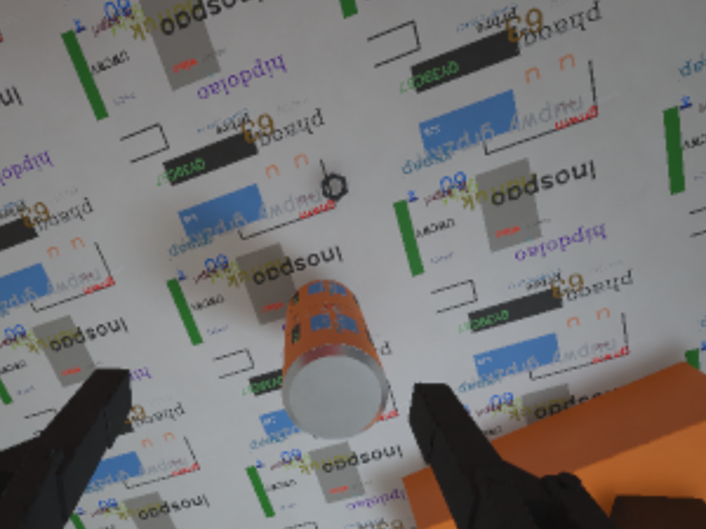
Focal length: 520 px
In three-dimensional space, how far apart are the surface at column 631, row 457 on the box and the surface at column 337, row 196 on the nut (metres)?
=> Roughly 0.253 m.
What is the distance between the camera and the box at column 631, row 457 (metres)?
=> About 0.36 m.
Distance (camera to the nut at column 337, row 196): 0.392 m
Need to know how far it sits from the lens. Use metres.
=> From what you told me, 0.392 m.
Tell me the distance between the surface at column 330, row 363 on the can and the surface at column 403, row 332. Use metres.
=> I get 0.166 m.
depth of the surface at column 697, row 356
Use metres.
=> It's 0.46 m away.
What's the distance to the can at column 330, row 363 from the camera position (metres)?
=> Depth: 0.273 m.
